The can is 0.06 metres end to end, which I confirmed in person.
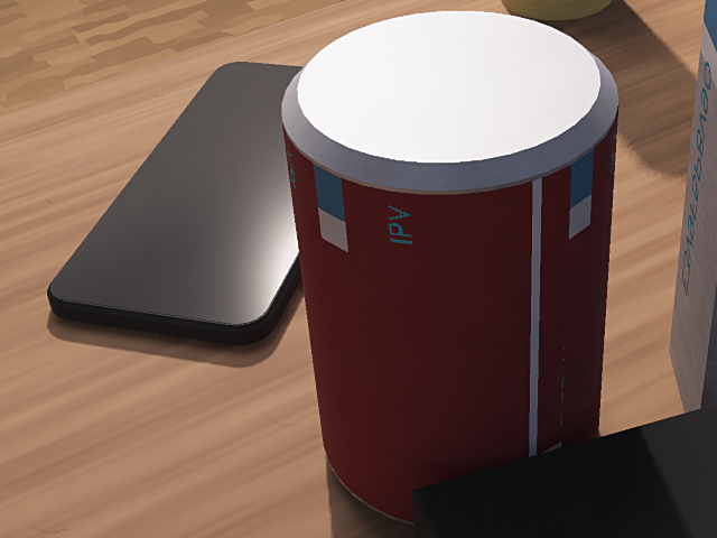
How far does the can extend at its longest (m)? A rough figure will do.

0.06 metres

